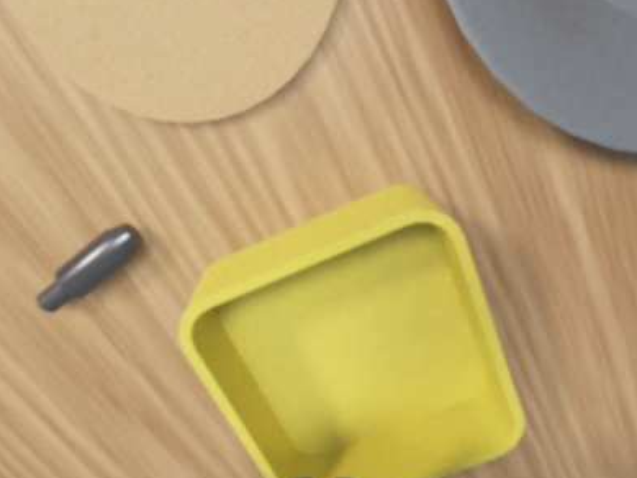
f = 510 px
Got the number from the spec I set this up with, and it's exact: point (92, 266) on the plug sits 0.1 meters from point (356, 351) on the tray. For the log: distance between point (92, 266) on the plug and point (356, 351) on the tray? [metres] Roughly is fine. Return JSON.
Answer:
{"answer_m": 0.1}
